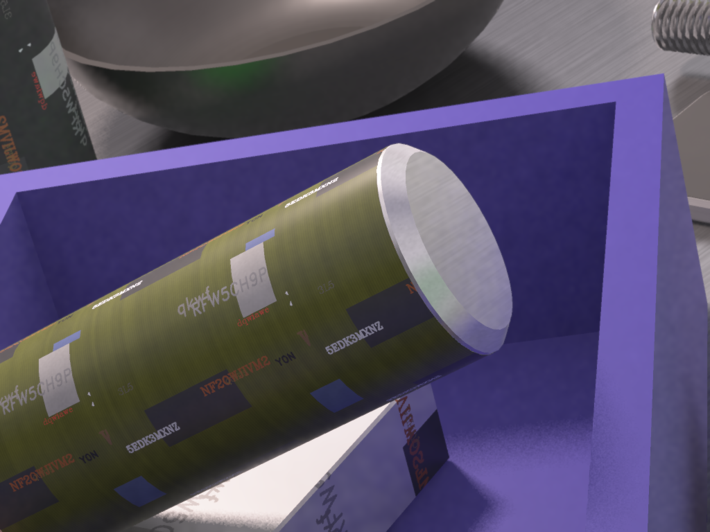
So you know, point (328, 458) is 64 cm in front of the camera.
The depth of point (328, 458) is 64 cm.
